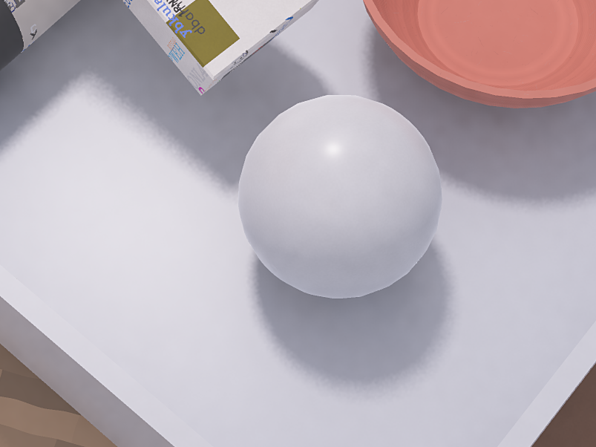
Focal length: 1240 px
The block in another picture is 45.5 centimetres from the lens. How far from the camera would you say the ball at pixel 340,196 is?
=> 37.4 centimetres.
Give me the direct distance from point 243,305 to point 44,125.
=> 10.2 centimetres.
